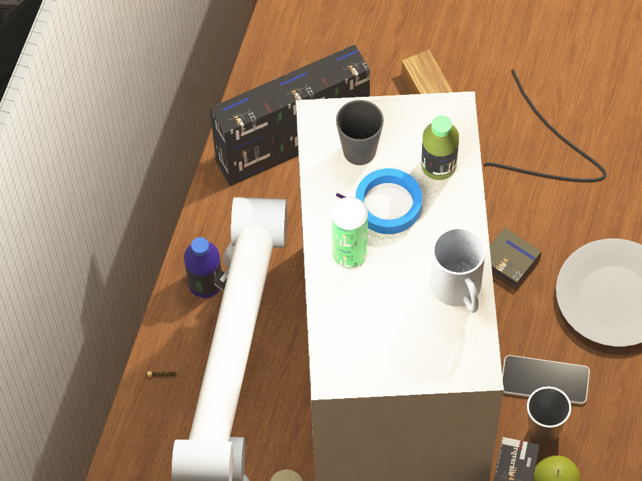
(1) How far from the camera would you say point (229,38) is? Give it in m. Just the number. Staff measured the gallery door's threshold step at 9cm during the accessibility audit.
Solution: 4.69
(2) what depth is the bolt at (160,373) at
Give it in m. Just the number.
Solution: 3.65
